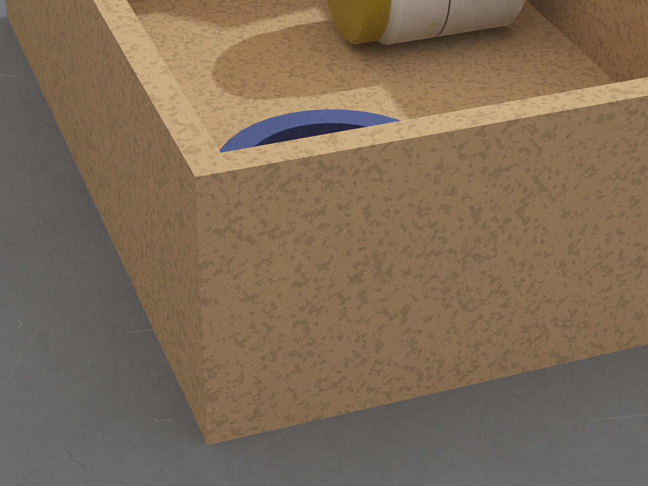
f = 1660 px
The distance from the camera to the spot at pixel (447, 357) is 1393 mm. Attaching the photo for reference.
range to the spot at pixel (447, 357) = 1393 mm
